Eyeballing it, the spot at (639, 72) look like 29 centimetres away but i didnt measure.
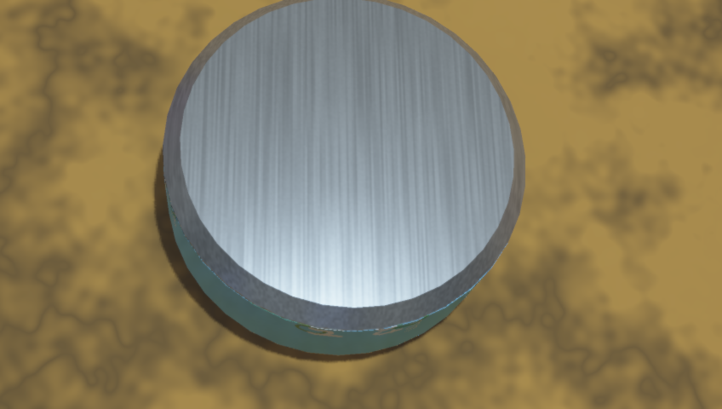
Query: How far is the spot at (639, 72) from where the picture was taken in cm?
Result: Roughly 28.4 centimetres.
